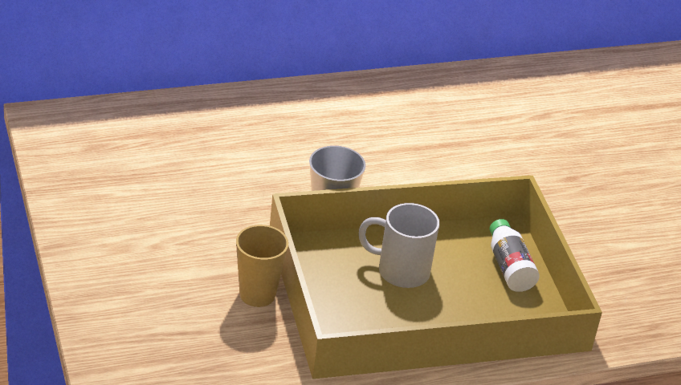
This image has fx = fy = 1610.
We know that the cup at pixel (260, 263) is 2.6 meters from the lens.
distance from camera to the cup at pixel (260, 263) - 2.6 meters
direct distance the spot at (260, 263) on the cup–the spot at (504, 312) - 0.43 meters
